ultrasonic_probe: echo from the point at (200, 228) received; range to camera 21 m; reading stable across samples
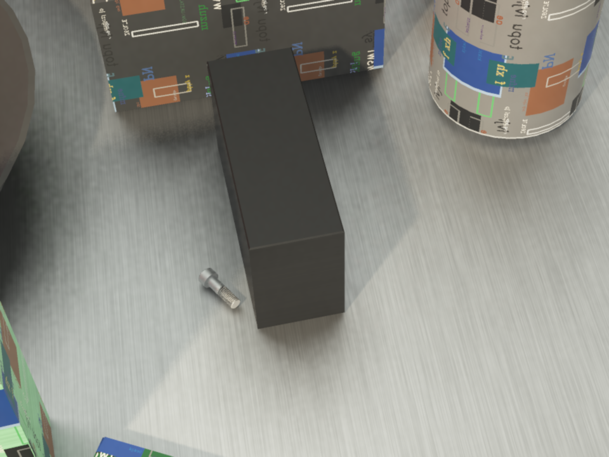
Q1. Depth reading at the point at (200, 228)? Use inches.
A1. I think there's been a mix-up: it looks like 21 in, not 21 m.

